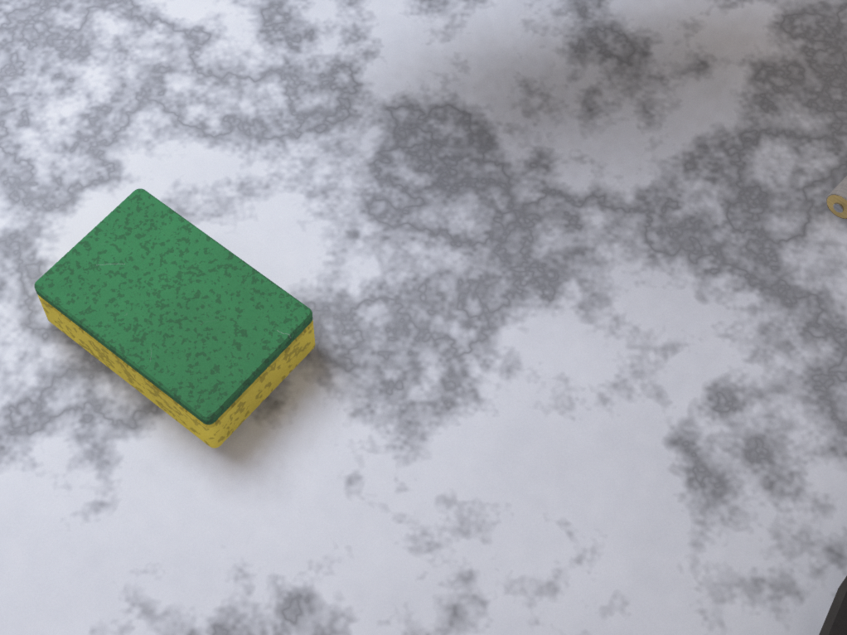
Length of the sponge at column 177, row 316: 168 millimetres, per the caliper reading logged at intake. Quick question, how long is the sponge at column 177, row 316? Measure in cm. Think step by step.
Real span: about 16.8 cm (as stated)
Answer: 16.8 cm
